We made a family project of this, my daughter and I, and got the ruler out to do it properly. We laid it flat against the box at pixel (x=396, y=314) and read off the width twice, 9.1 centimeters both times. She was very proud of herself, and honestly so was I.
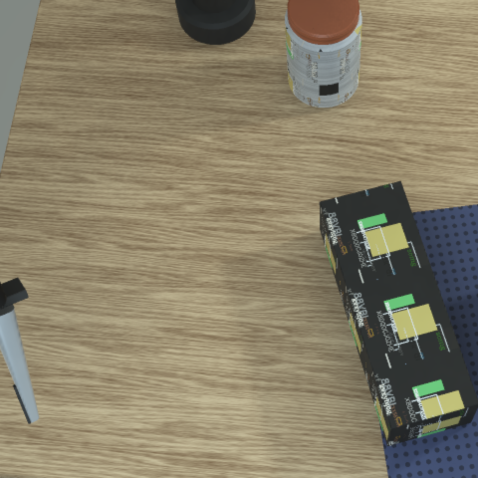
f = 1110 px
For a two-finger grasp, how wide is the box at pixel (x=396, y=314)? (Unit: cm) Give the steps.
True size ~ 9.1 cm (given)
No estimate is needed, so the answer is 9.1 cm.
